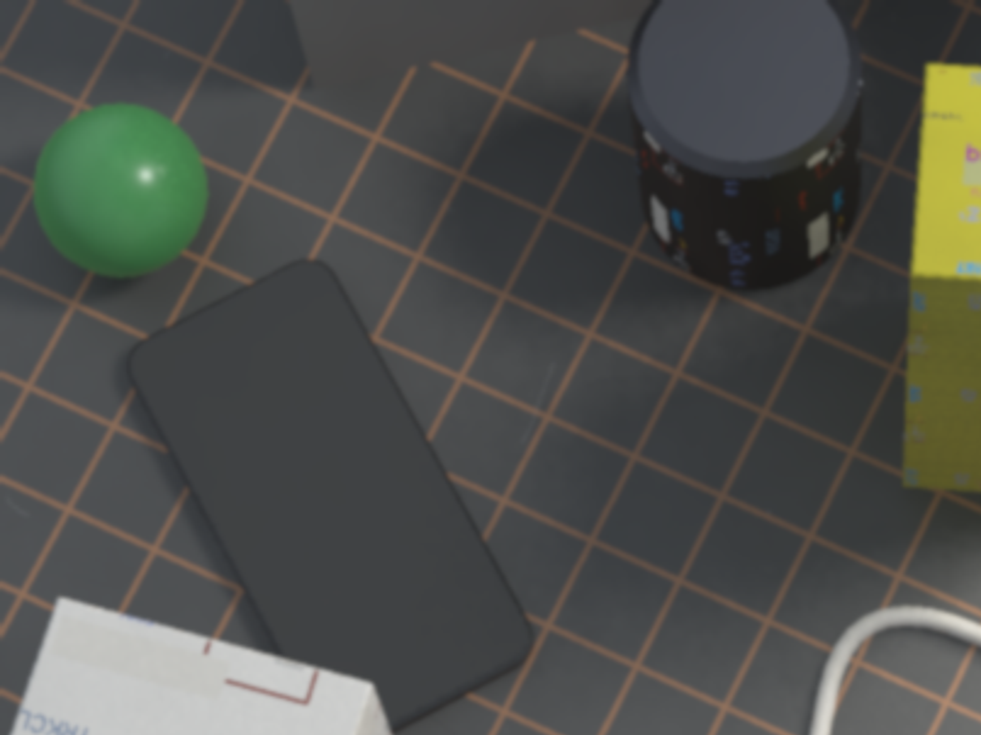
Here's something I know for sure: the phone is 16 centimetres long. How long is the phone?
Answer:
16 centimetres
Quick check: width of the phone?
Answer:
8 centimetres
